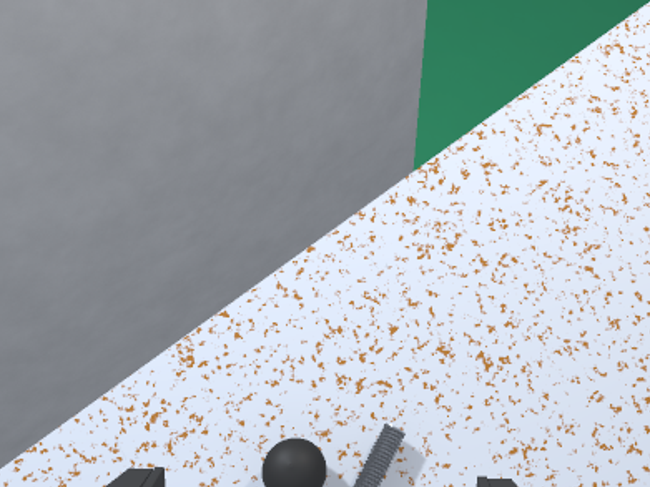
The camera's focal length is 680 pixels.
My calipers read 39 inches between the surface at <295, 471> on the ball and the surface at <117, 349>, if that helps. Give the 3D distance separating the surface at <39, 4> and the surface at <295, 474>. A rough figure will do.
23 inches
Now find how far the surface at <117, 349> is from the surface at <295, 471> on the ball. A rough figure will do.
39 inches
